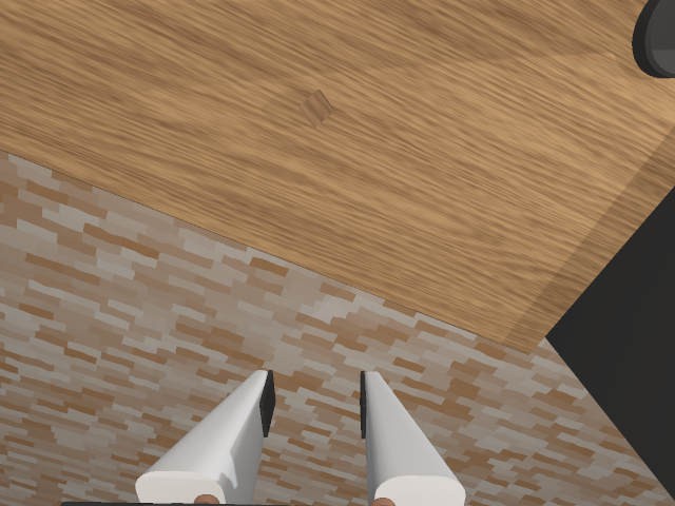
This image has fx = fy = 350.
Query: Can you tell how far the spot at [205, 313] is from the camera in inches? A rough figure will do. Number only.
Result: 63
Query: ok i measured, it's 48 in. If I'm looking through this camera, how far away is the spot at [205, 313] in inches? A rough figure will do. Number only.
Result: 48
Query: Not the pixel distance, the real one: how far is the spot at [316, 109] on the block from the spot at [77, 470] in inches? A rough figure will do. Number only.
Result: 82
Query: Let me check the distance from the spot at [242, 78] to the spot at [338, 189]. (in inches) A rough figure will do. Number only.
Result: 5
